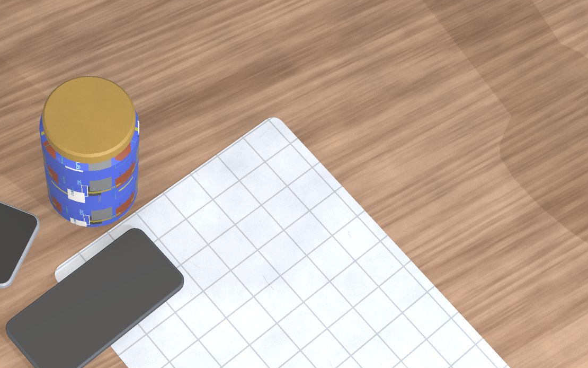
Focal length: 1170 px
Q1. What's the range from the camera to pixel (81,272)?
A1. 102.2 centimeters.

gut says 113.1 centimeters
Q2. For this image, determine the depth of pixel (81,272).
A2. 102.2 centimeters.

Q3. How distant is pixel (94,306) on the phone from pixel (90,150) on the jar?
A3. 15.6 centimeters.

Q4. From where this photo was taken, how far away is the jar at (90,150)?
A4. 92.9 centimeters.

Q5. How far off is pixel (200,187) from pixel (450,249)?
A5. 23.9 centimeters.

